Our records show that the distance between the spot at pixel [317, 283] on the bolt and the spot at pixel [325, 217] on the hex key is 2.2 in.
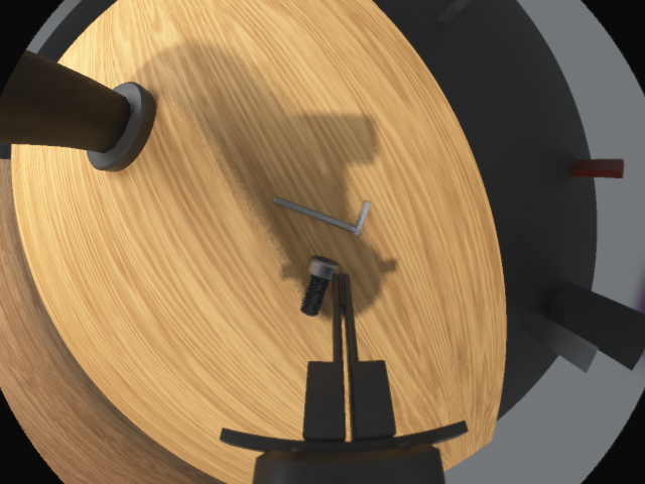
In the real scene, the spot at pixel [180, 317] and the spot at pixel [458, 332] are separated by 13.3 in, point to point.
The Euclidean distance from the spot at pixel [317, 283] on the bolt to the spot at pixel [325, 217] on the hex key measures 2.2 in.
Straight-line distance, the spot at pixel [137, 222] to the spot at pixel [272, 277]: 6.1 in.
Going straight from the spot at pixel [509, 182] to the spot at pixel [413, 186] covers 74.5 in.
